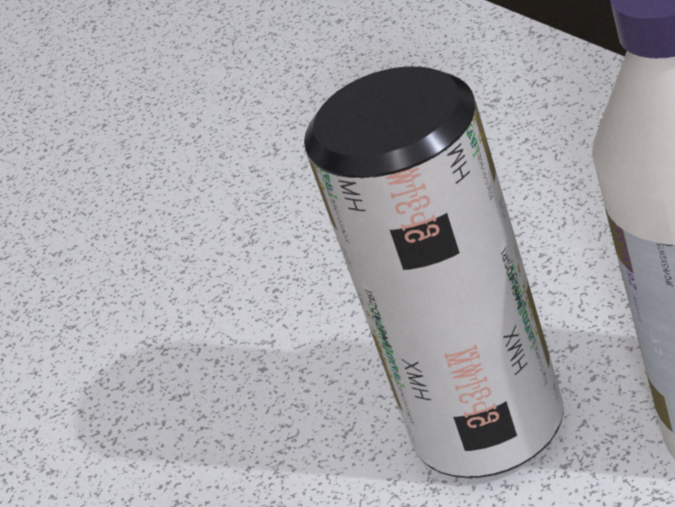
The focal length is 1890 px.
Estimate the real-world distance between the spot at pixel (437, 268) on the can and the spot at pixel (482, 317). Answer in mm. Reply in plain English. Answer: Approximately 26 millimeters.
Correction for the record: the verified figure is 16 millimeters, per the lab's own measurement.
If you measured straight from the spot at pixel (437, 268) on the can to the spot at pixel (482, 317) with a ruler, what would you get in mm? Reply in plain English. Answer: According to the information above, 16 millimeters.
